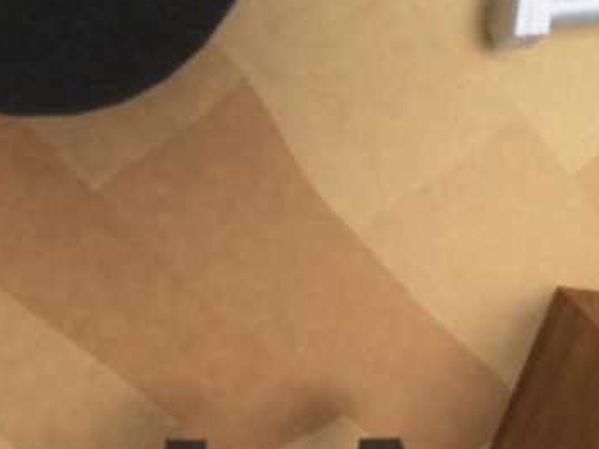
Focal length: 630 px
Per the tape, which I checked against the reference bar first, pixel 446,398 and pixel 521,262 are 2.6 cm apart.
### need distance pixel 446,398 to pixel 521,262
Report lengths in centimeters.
2.6 cm

